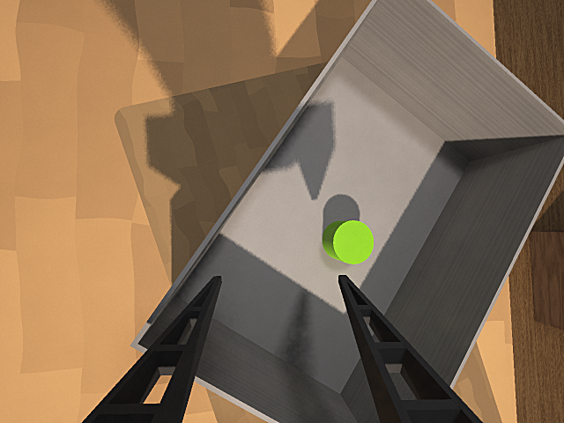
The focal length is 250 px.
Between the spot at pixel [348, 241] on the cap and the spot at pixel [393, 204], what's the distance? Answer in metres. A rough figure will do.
0.06 m

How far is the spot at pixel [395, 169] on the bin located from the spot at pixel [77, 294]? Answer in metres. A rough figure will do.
0.25 m

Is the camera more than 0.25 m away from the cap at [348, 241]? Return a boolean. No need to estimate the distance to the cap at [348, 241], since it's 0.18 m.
false

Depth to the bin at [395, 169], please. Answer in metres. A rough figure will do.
0.22 m

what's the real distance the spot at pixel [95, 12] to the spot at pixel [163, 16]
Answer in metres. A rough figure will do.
0.05 m

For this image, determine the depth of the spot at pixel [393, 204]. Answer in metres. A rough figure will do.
0.21 m

